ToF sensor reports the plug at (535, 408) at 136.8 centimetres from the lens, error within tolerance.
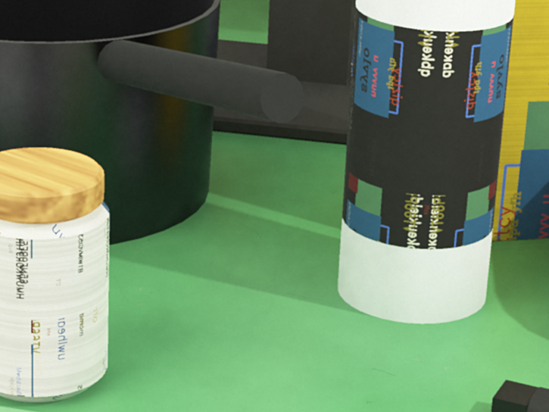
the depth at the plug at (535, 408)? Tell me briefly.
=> The camera is 136.8 centimetres from the plug at (535, 408).
